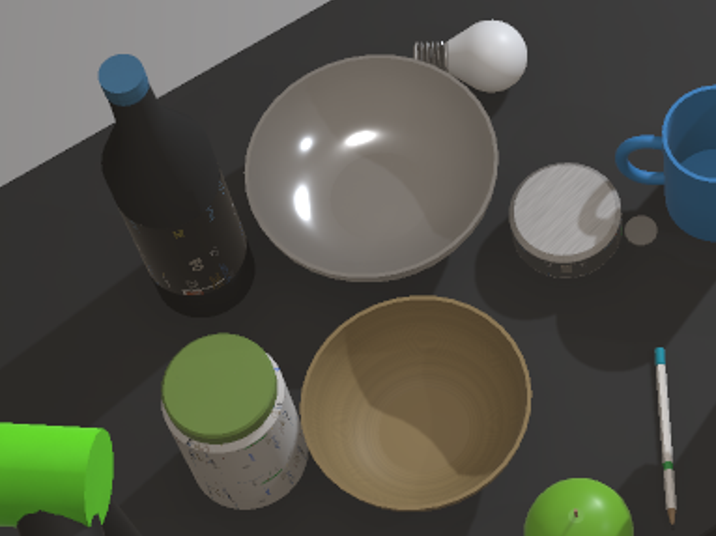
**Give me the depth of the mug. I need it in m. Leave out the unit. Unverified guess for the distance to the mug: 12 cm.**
1.93

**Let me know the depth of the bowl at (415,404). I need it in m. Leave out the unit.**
1.83

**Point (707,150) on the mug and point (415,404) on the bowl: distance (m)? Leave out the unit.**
0.3

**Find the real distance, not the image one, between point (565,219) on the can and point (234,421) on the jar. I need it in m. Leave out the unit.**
0.31

